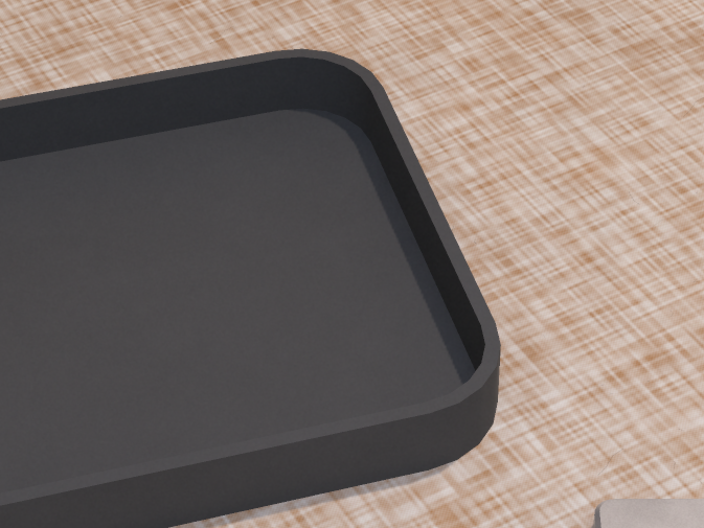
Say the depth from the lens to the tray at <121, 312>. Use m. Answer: about 0.989 m
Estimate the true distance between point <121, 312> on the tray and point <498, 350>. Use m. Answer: about 0.179 m
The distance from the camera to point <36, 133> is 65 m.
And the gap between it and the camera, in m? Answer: Roughly 1.062 m. The 65 m figure must have the wrong number or unit.
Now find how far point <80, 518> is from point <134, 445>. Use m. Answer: about 0.057 m
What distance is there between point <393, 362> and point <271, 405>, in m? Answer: about 0.059 m
